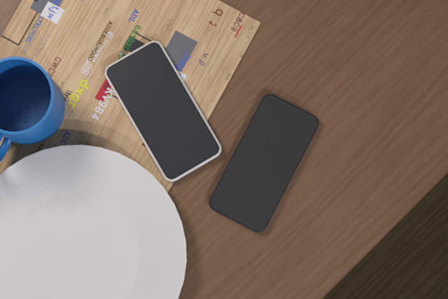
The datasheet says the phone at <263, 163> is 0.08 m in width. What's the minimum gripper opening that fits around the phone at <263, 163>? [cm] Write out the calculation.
Physical size ≈ 8.0 cm (as stated)
Answer: 8.0 cm
